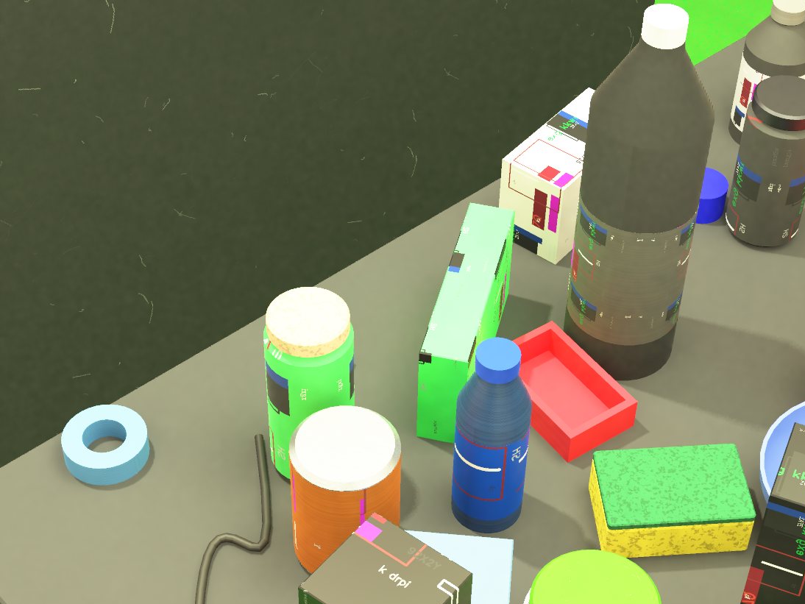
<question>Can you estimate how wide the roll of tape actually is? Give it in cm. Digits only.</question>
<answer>6</answer>
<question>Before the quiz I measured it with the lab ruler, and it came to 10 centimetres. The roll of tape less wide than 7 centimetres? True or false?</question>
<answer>false</answer>
